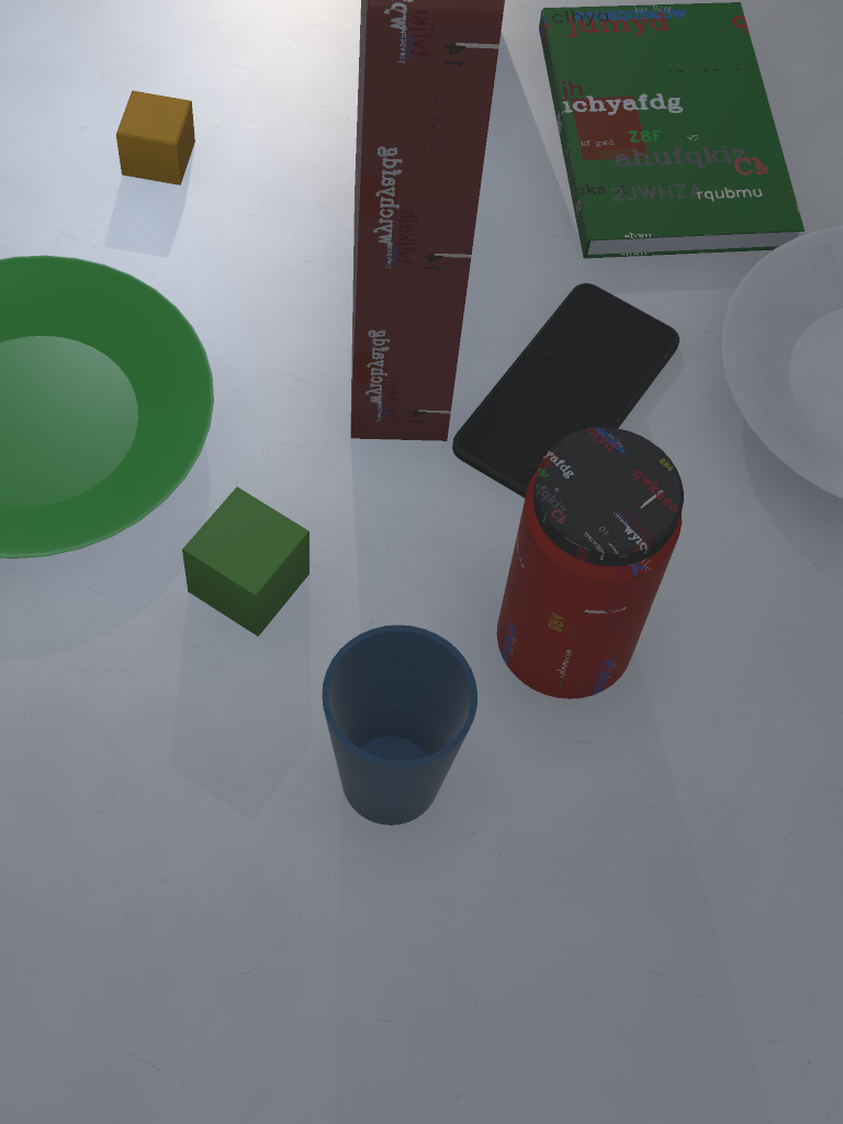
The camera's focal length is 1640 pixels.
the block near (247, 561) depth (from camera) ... 81 cm
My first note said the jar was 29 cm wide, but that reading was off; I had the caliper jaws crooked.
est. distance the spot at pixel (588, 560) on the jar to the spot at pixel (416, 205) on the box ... 18 cm
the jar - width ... 7 cm
